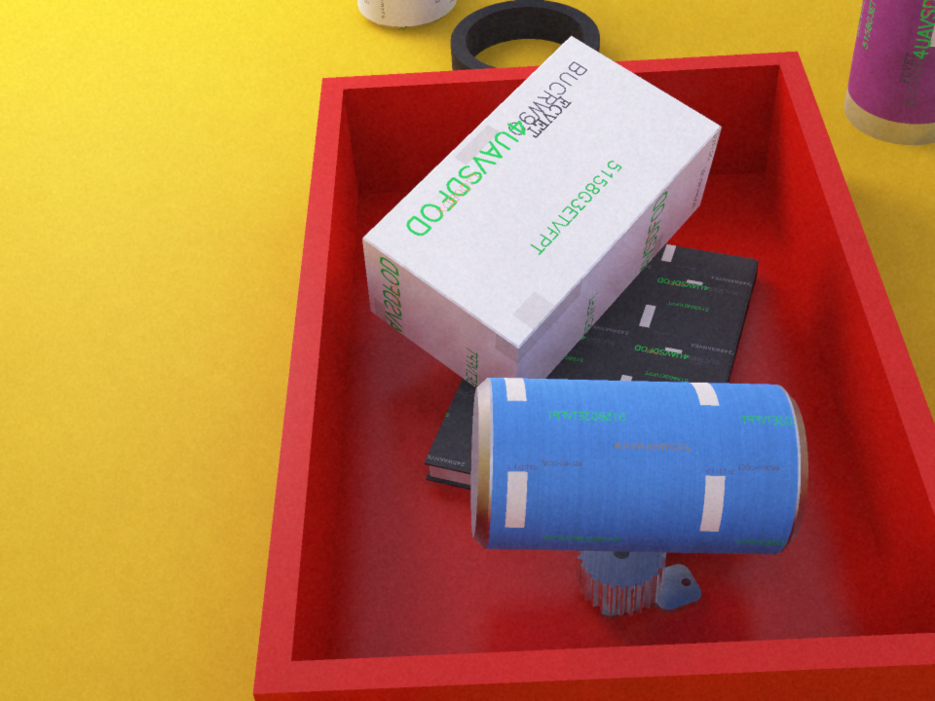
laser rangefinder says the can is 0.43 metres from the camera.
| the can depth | 0.43 metres. |
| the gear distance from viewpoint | 0.48 metres. |
